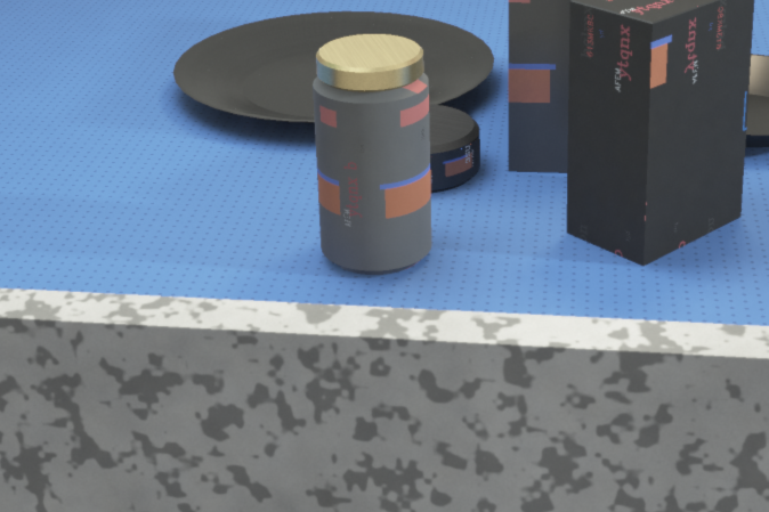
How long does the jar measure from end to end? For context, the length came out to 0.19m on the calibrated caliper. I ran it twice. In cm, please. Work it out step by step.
Physical span ≈ 19.0 cm (as stated)
There's nothing to calculate: the length is 19.0 cm.
